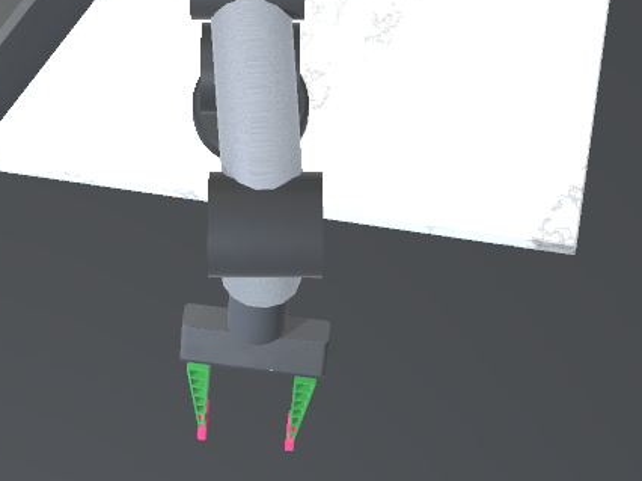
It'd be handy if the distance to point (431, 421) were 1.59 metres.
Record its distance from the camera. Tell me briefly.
4.91 metres.
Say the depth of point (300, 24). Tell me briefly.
Roughly 4.11 metres.
